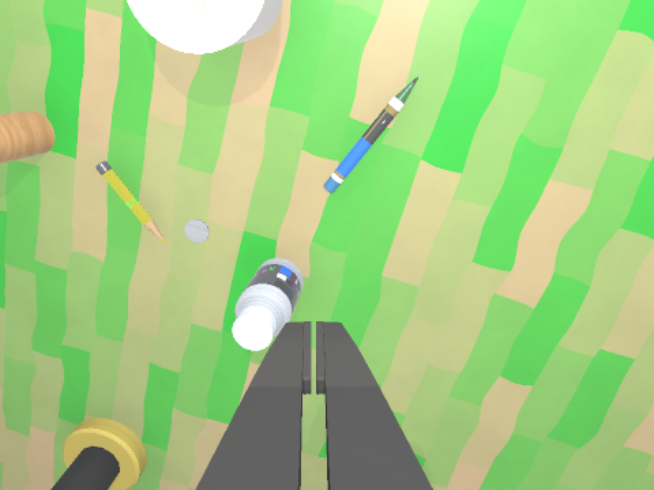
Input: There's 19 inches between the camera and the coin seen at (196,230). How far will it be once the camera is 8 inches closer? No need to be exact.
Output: 11 inches.
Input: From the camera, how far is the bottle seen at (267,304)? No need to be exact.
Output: 16 inches.
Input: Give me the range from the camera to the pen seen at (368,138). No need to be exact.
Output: 17 inches.
